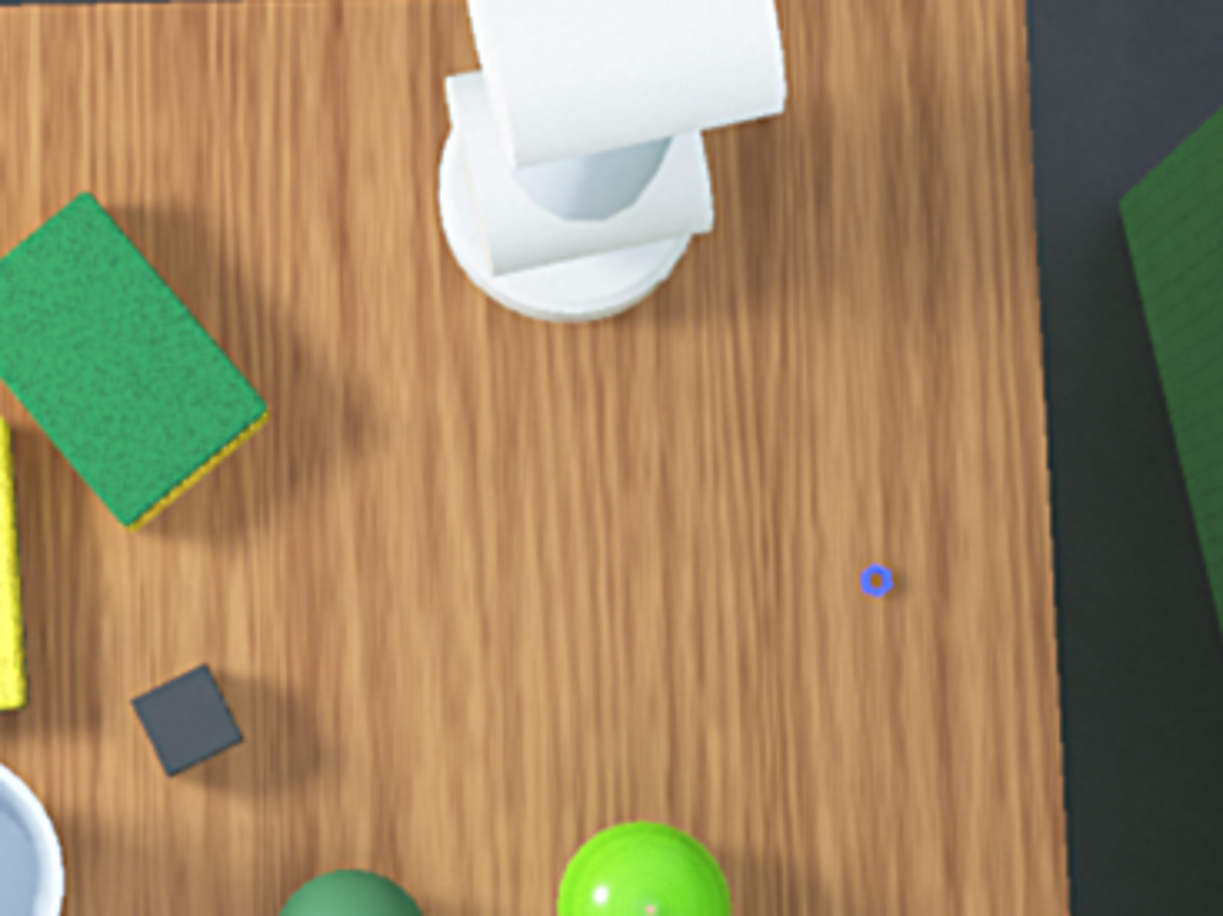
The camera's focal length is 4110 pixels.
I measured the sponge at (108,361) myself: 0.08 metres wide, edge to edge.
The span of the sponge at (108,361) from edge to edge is 0.08 metres.
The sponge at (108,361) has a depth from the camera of 1.77 metres.
